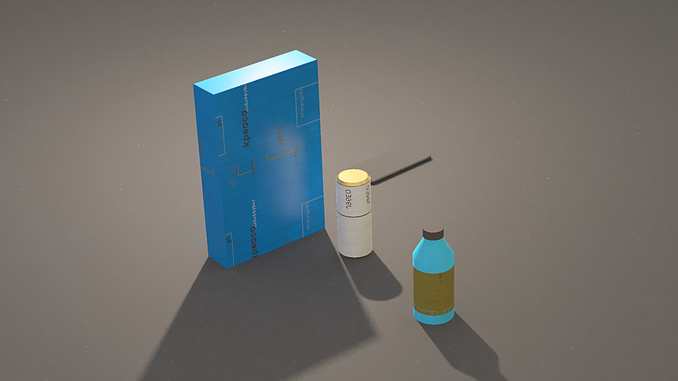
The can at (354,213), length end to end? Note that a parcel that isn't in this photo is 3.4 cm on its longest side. 14 cm
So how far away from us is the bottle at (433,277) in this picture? 207 cm
